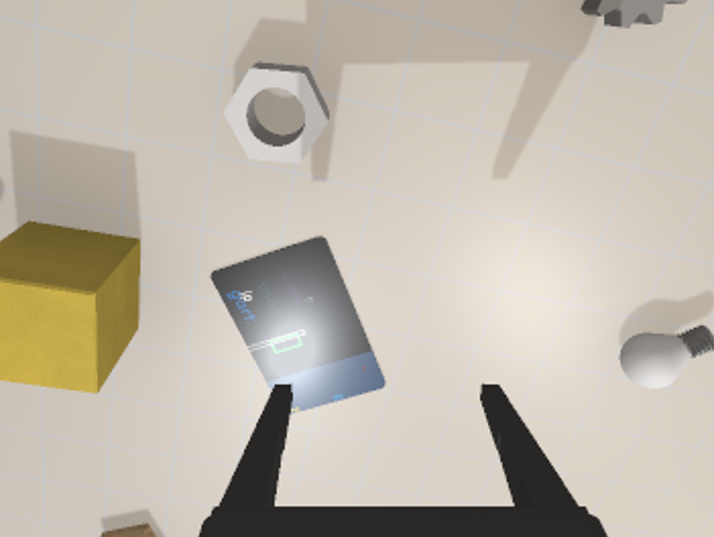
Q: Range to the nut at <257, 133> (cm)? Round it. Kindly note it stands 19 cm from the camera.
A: 19
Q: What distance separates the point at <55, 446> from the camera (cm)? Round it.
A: 28
